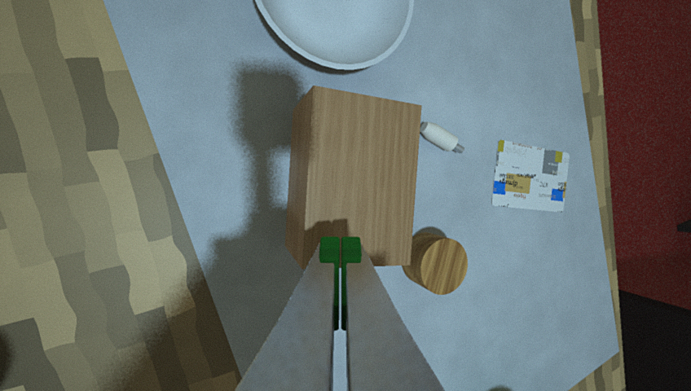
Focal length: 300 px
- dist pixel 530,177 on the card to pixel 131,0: 298 mm
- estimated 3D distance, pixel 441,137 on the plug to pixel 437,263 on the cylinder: 87 mm
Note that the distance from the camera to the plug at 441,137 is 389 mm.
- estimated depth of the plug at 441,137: 389 mm
